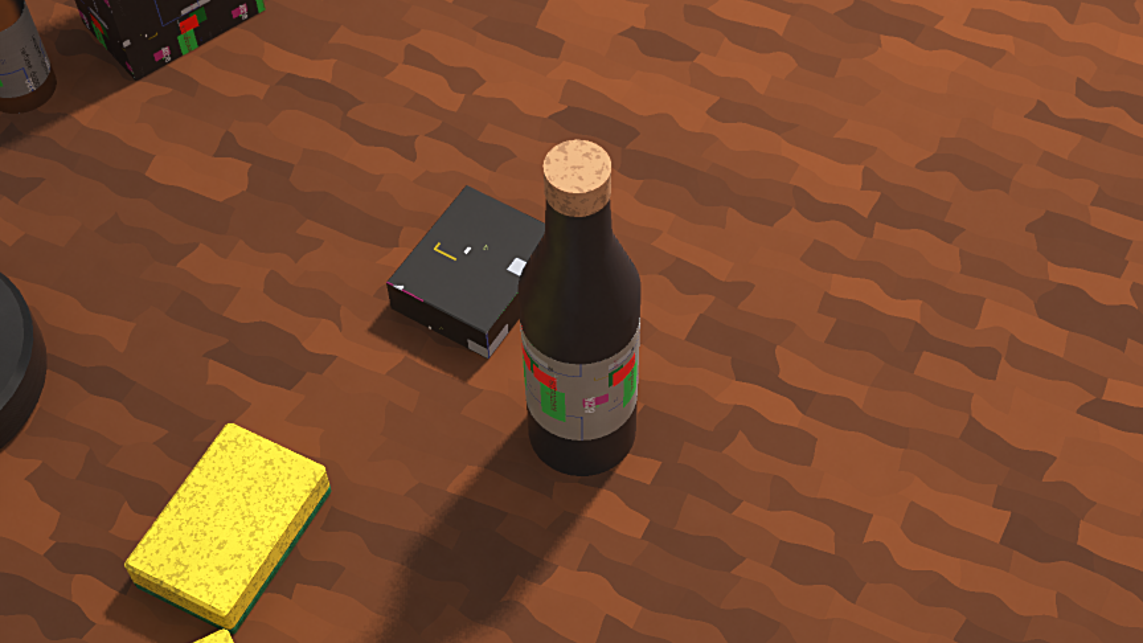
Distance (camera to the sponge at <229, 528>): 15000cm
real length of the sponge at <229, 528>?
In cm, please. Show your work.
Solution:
15000cm can't be right, so I'll go by the picture.
Depth ≈ 87.2 cm
Edge pixels: (174, 606), (282, 447)
Size in the image = √((282 - 174)² + (606 - 447)²) = 192 px
Focal length ≈ 1670 px
Actual size = depth × size in the image / focal length = 87.2 × 192 / 1670 = 10.0 cm
